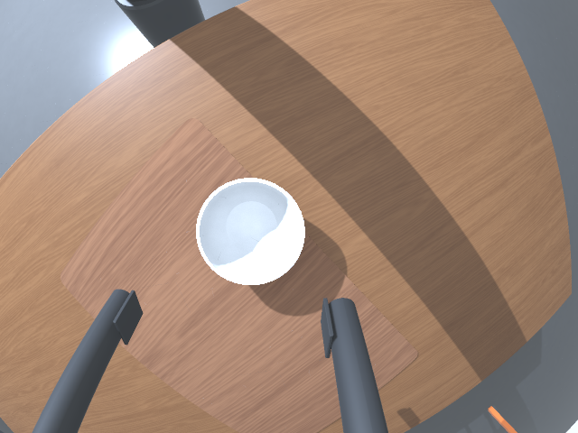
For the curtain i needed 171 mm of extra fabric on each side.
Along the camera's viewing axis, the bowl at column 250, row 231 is 278 mm out.
